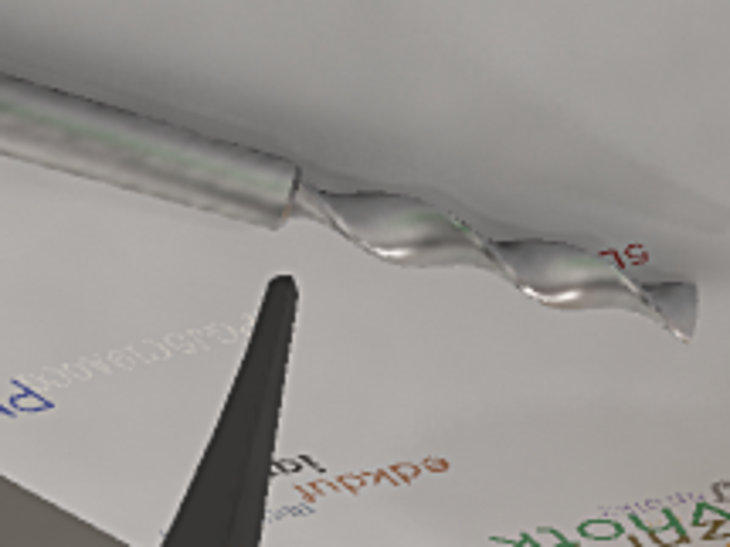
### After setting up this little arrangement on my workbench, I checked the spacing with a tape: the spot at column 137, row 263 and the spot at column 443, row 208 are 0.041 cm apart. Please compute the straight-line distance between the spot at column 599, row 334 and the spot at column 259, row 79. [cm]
Approx. 7.1 cm.

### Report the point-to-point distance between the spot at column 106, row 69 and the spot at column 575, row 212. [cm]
Approx. 6.4 cm.

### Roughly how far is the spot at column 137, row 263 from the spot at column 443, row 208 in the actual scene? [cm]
That 0.041 cm doesn't fit this picture. I'd estimate 4.9 cm.

